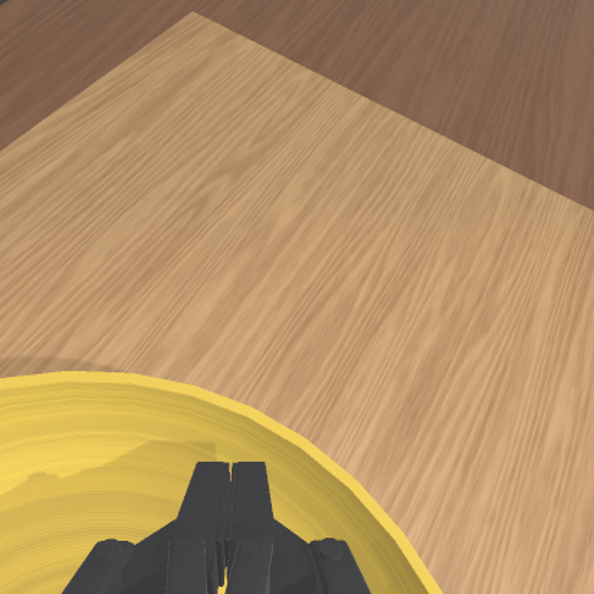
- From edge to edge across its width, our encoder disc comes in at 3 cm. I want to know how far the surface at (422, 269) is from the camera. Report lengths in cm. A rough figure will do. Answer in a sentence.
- The distance from the camera to the surface at (422, 269) is 24 cm.
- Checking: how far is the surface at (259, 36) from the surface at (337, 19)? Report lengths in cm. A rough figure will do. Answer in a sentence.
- The surface at (259, 36) and the surface at (337, 19) are 6 cm apart.
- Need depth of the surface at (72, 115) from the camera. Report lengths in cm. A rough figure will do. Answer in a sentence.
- The scene depth at the surface at (72, 115) is 25 cm.
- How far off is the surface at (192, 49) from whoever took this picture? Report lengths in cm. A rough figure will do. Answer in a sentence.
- The camera is separated from the surface at (192, 49) by 29 cm.
